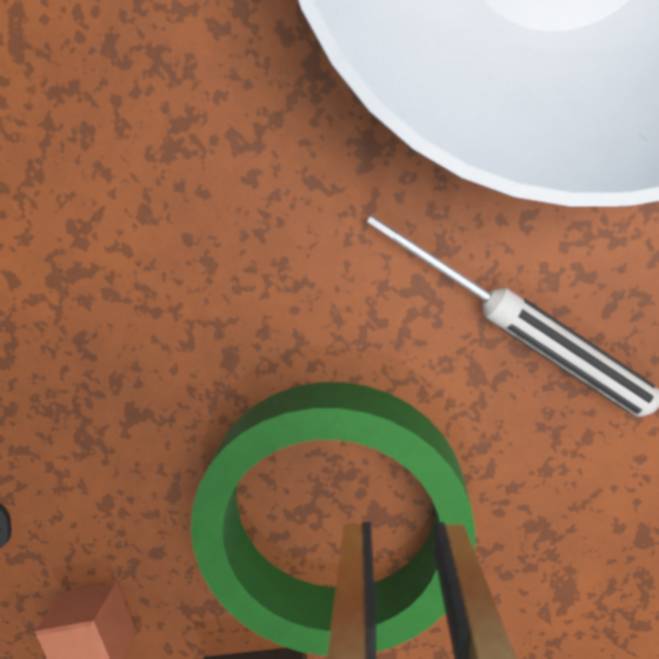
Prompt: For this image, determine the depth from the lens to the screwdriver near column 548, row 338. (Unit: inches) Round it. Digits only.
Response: 8

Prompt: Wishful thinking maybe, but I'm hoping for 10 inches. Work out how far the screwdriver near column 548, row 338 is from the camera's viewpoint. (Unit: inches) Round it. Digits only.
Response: 8

